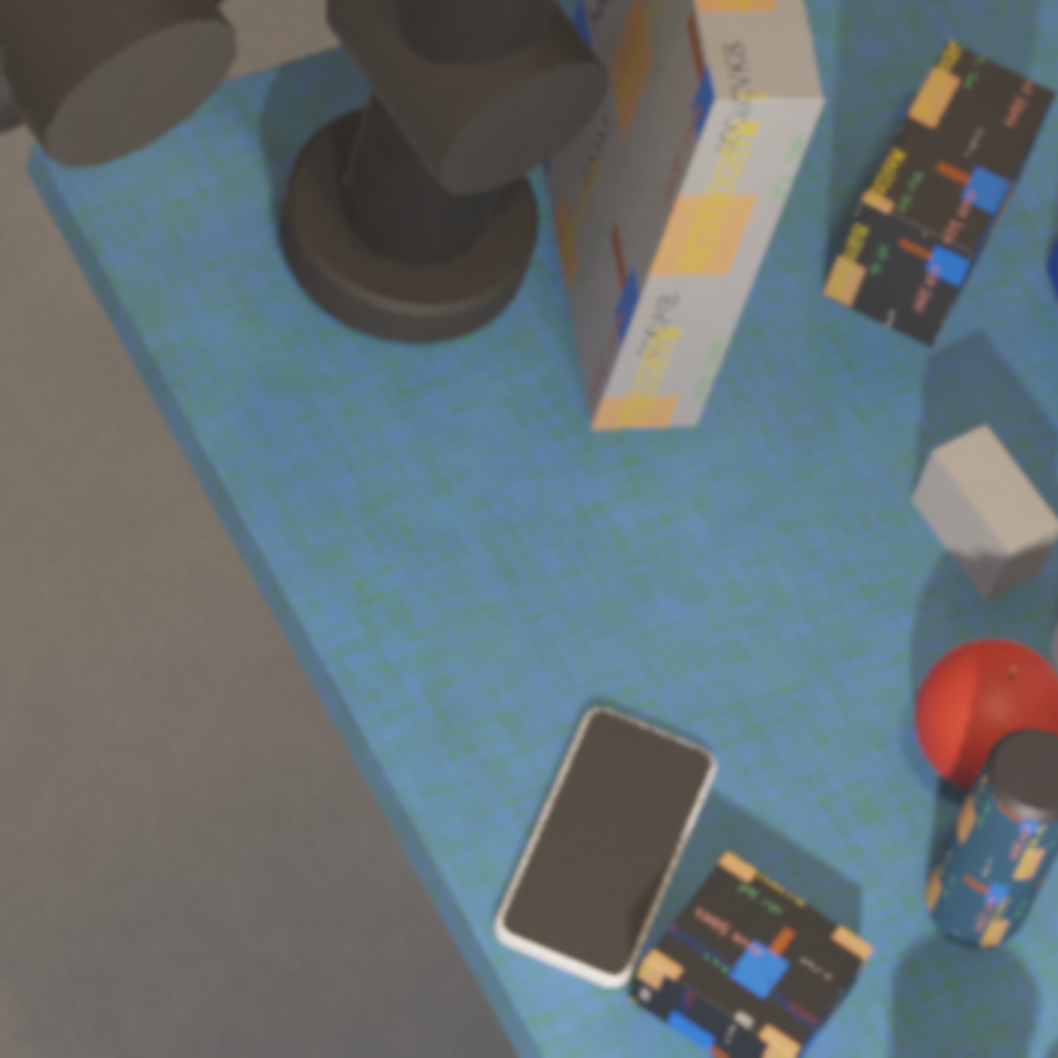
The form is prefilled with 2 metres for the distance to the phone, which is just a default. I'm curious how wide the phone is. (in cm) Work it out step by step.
Distance from the camera ≈ 400.4 cm
Opposite edges: (542, 820), (671, 874)
Size in pixels = sqrt((671 - 542)^2 + (874 - 820)^2) = 140 px
Focal length ≈ 8070 px
Physical size = distance from the camera * size in pixels / focal length = 400.4 * 140 / 8070 = 6.9 cm
